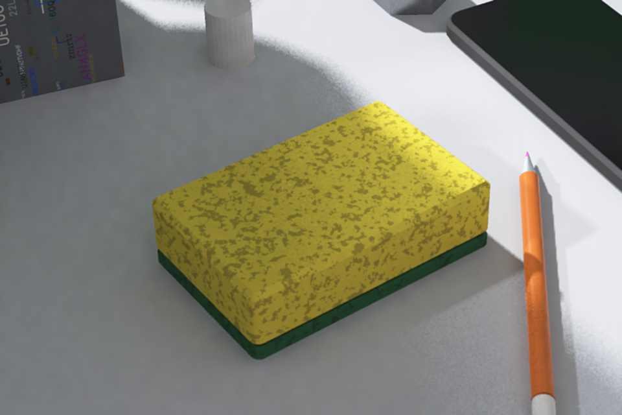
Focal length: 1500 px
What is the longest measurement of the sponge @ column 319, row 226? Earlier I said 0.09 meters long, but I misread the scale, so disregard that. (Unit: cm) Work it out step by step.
Distance from the camera ≈ 52.5 cm
Opposite edges: (186, 290), (454, 156)
Size in pixels = √((454 − 186)² + (290 − 156)²) = 300 px
True size = distance from the camera × size in pixels / focal length = 52.5 × 300 / 1500 = 10.5 cm
